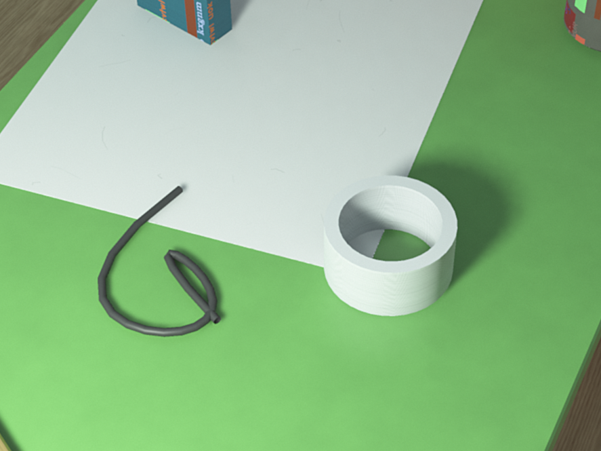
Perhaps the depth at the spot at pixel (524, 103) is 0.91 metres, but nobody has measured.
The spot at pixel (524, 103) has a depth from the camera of 1.155 metres.
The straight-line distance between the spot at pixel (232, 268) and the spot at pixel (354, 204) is 0.104 metres.
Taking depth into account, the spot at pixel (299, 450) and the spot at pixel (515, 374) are 0.165 metres apart.
